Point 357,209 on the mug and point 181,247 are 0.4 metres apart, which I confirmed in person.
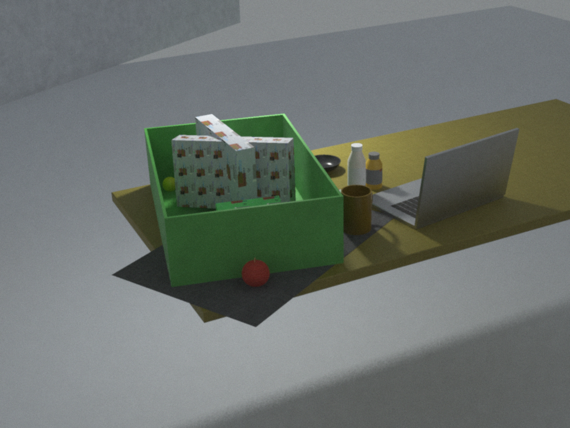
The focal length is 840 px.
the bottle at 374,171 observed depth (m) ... 2
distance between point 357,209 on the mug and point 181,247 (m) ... 0.4
